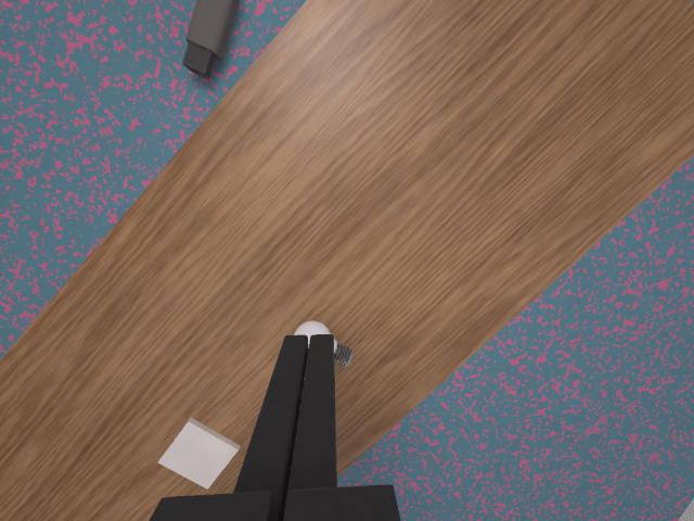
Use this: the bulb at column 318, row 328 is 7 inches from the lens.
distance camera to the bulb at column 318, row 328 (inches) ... 7
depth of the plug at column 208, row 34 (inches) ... 6
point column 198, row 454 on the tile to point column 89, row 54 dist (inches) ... 10
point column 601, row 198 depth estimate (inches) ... 7
